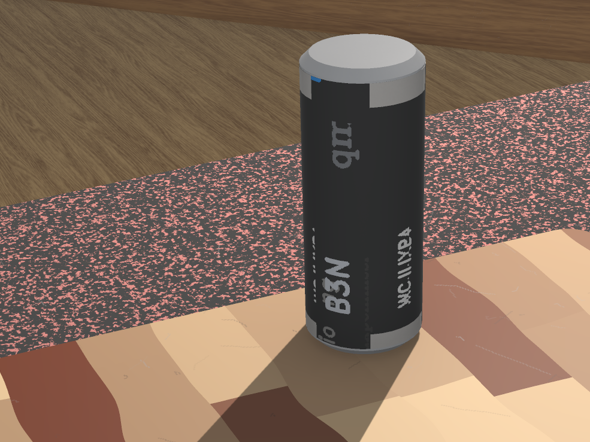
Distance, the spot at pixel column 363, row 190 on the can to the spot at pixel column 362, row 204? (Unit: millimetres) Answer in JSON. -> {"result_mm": 7}
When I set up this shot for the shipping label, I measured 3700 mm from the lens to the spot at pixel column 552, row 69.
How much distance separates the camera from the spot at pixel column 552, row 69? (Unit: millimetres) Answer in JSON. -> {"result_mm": 3700}
